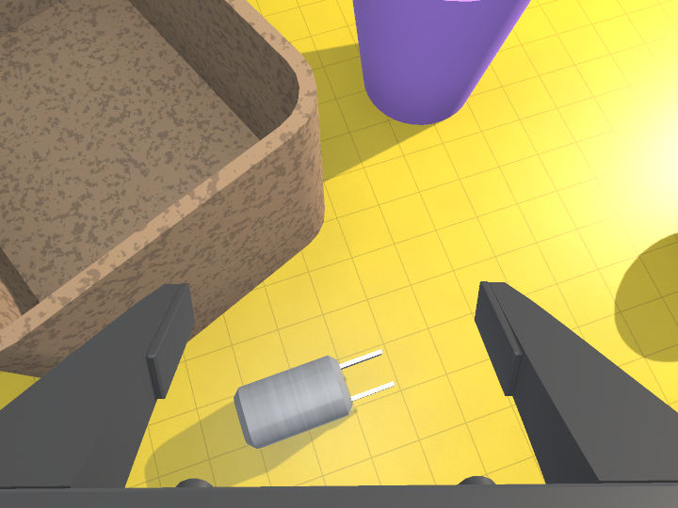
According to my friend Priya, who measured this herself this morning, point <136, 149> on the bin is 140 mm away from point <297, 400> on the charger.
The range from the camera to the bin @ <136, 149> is 241 mm.
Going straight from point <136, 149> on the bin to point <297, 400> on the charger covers 140 mm.
